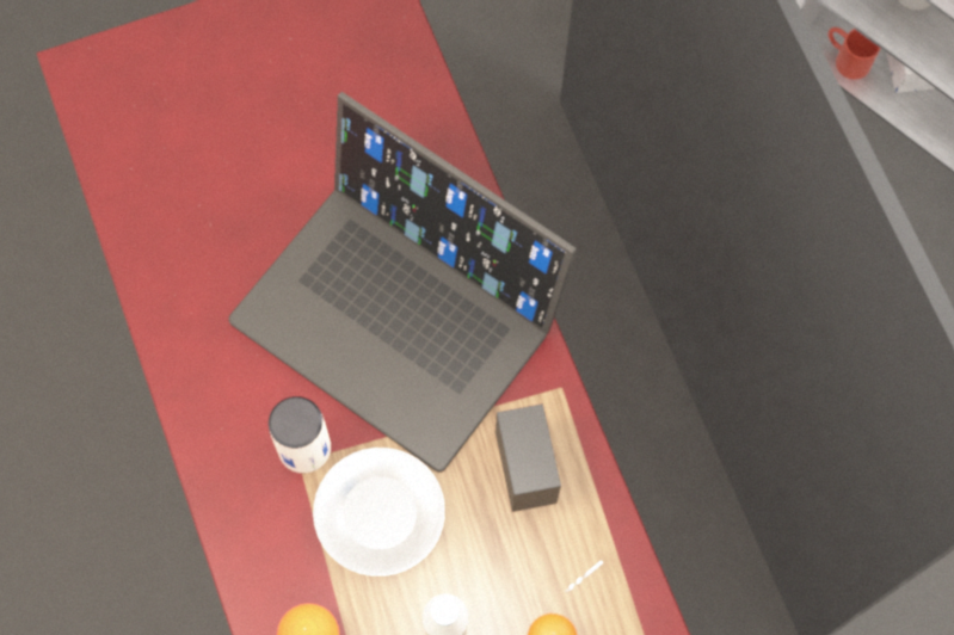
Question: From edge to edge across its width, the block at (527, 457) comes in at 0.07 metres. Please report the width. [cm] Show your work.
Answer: Actual span ≈ 7.0 cm (as stated)
No estimate is needed, so the answer is 7.0 cm.
